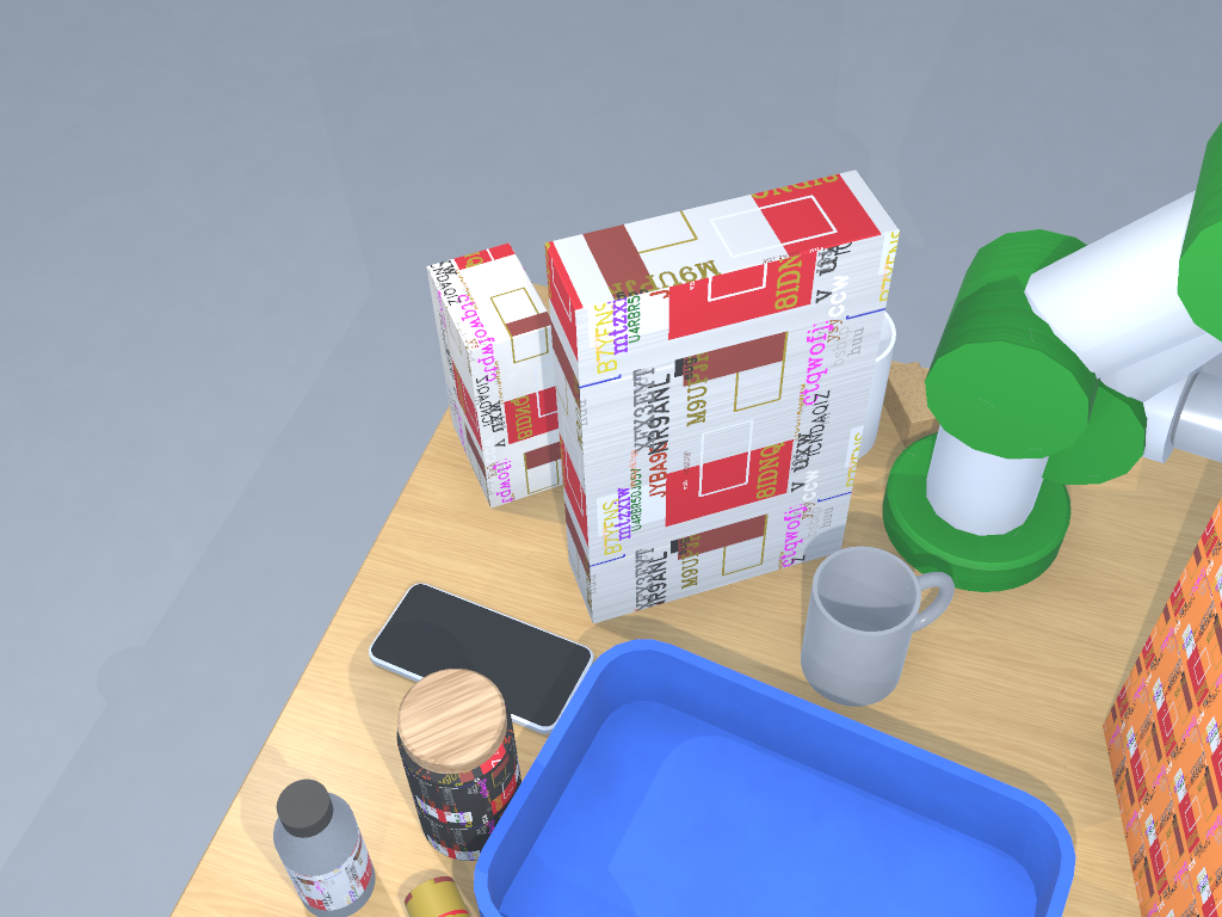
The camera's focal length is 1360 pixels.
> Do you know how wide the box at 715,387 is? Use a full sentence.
The physical width of the box at 715,387 comes out to 20.5 centimeters.
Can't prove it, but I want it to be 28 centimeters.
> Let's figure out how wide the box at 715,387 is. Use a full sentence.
Edge to edge, the box at 715,387 spans 20.5 centimeters.
